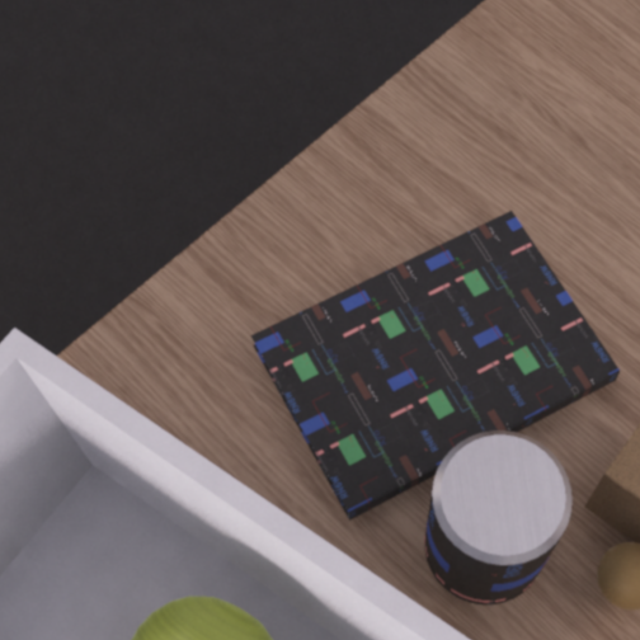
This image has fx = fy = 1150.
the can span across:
7 cm
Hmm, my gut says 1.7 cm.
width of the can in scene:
7 cm
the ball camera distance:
66.1 cm
